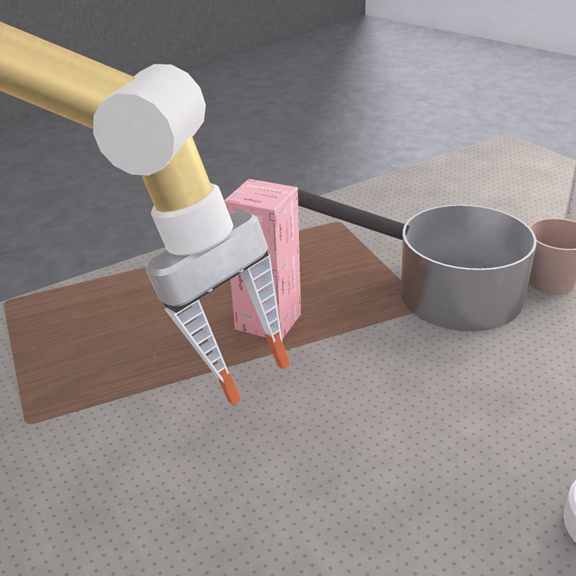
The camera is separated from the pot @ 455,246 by 42 inches.
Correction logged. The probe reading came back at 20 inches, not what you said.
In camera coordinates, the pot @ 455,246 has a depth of 20 inches.
